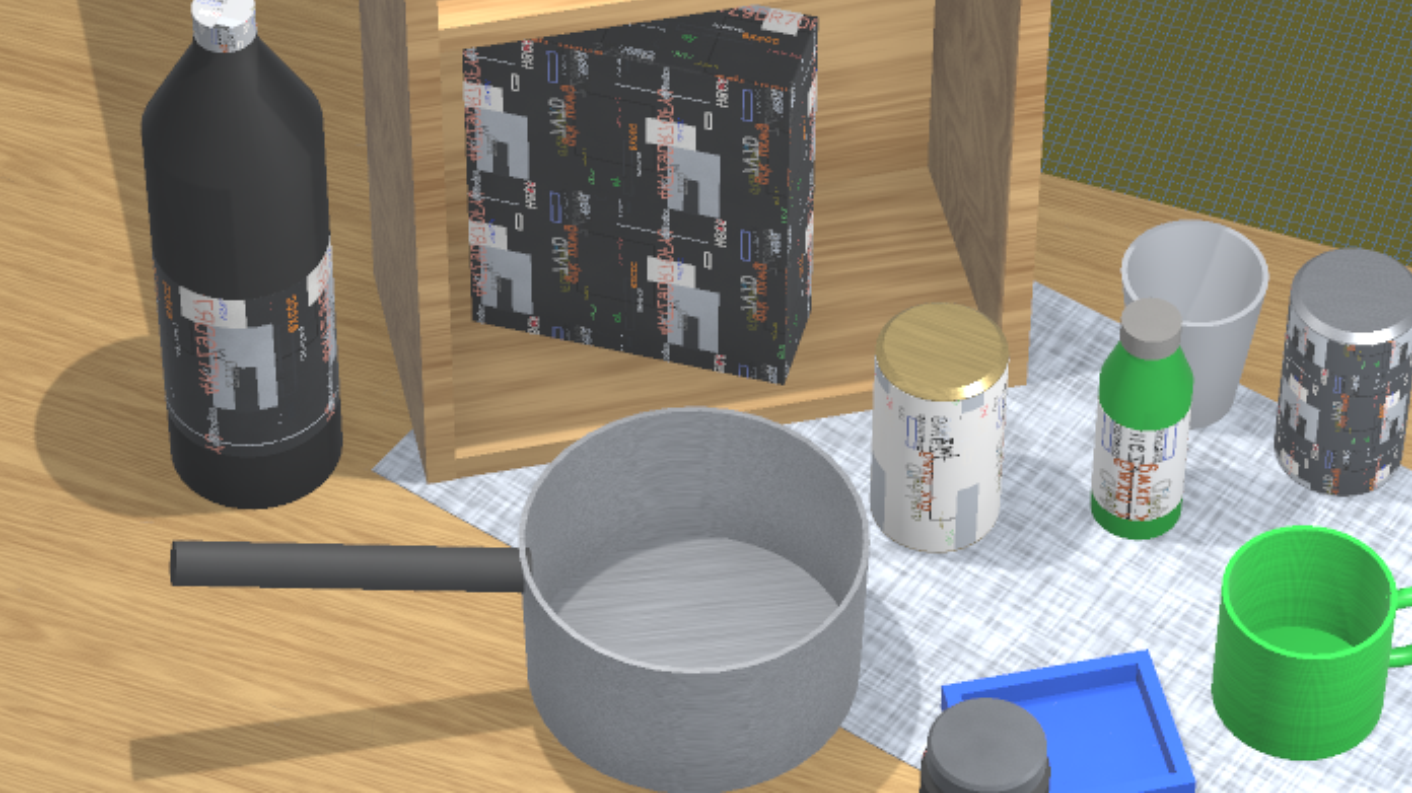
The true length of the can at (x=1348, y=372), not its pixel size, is 13 cm.
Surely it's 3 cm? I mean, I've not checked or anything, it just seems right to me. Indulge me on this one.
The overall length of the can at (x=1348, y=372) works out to 13 cm.
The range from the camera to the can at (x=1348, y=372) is 287 cm.
